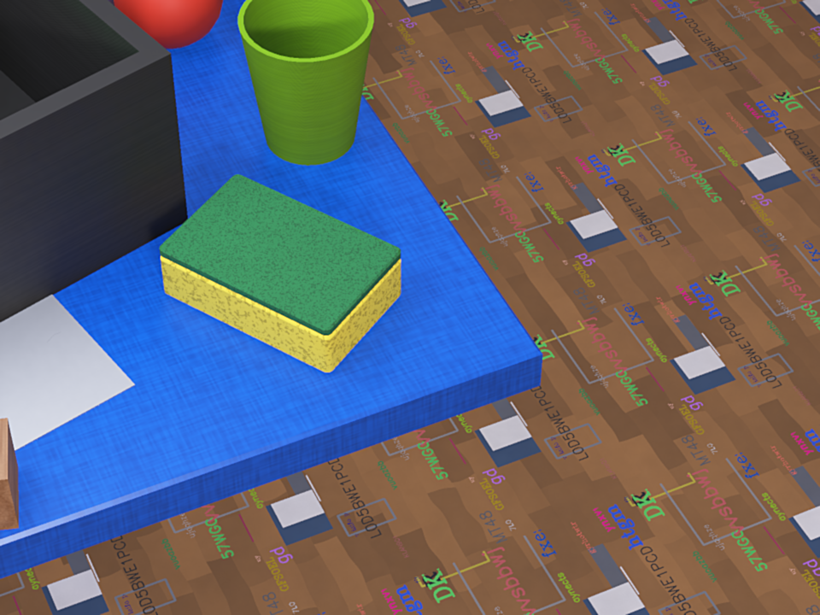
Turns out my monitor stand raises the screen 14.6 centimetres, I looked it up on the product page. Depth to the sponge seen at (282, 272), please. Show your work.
True size ~ 7.7 cm
Endpoints: (248, 334), (311, 208)
Apparent size = sqrt((311 - 248)**2 + (334 - 208)**2) = 141 px
Focal length ~ 1970 px
Depth = focal length * true size / apparent size = 1970 * 7.7 / 141 = 107.6 cm
